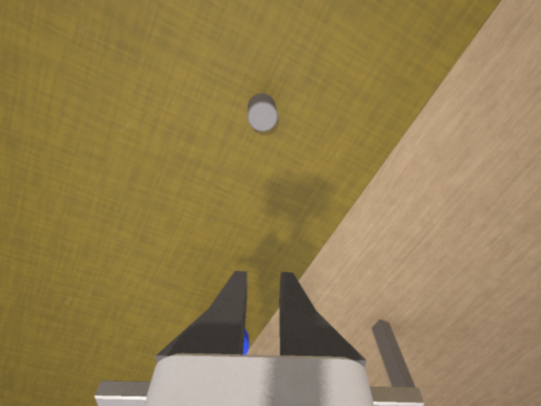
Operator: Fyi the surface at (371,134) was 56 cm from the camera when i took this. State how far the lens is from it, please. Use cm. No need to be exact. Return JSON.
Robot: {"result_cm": 56}
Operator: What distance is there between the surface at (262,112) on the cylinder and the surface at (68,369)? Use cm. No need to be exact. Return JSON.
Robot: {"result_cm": 72}
